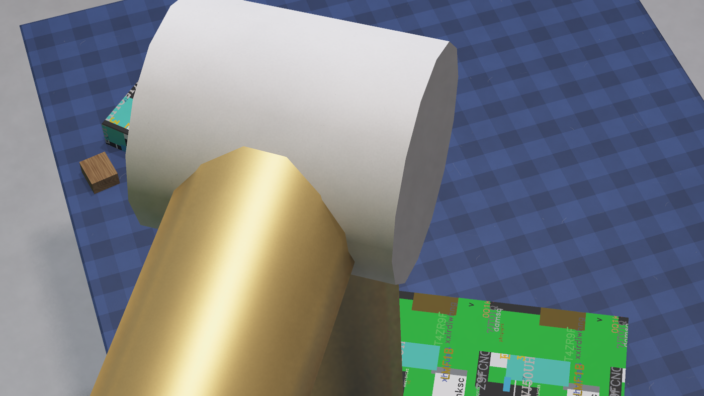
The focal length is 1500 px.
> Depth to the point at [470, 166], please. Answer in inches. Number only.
51.4
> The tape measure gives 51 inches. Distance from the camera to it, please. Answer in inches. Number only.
51
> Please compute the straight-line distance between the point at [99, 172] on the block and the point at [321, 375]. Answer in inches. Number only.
25.2
